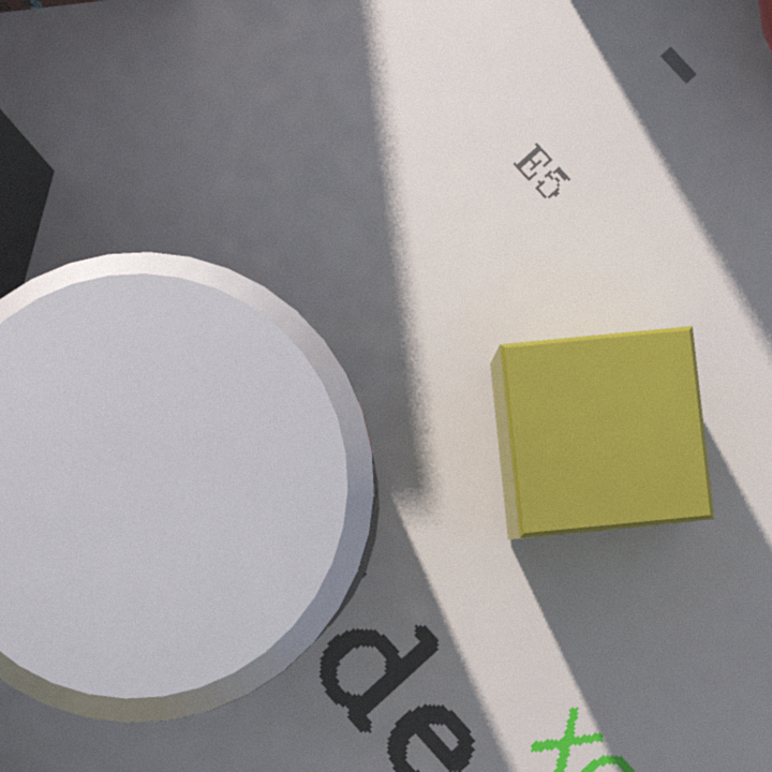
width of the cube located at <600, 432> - 4 cm
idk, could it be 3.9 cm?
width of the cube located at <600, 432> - 4 cm
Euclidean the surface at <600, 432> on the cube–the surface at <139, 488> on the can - 10.8 cm
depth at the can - 28.2 cm
